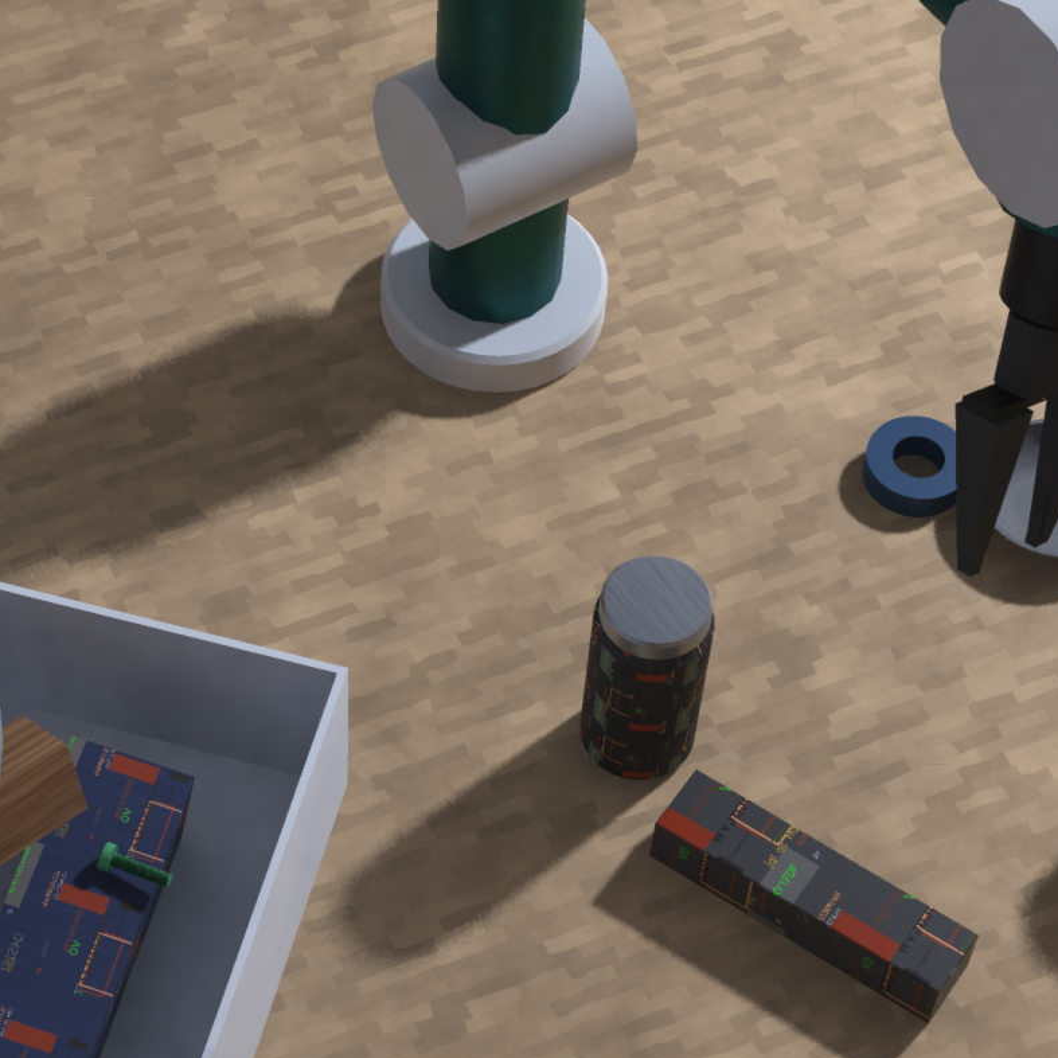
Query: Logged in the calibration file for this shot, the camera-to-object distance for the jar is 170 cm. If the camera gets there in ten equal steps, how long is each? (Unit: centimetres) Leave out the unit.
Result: 17
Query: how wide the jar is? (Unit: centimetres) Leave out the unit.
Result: 7
